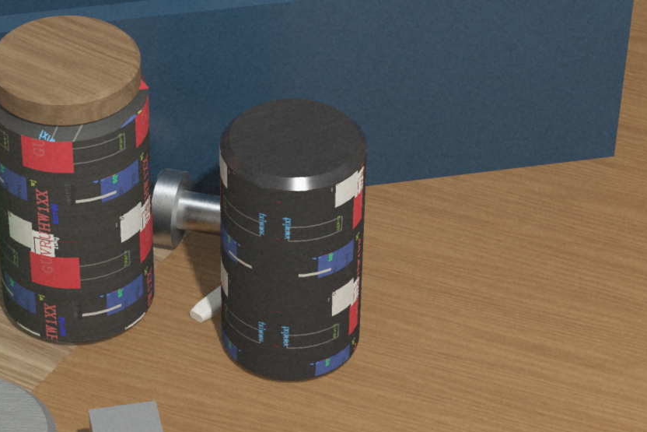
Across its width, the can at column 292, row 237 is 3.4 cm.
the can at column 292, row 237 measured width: 3.4 cm
